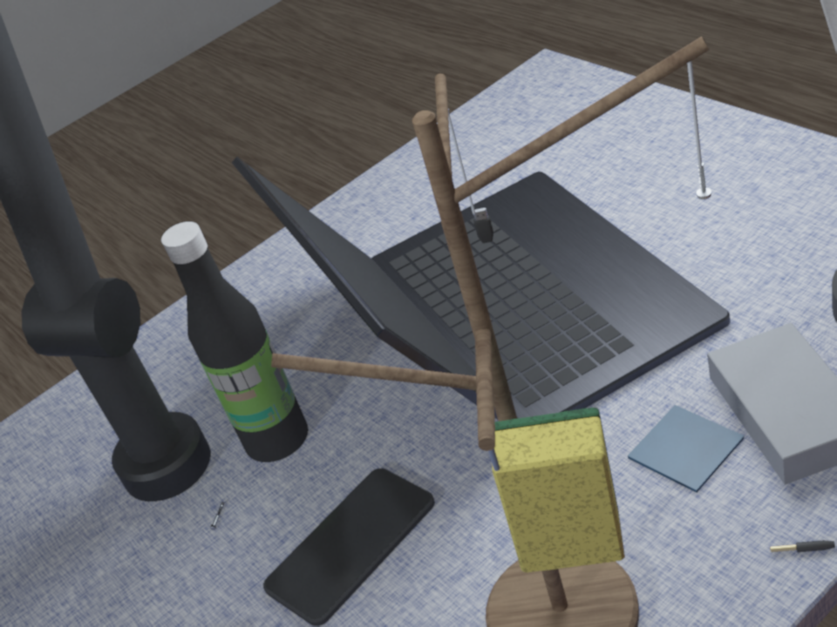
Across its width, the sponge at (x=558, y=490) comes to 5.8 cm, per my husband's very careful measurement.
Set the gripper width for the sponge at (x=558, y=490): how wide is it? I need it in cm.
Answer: 5.8 cm
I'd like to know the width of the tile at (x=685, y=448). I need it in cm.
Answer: 6.3 cm
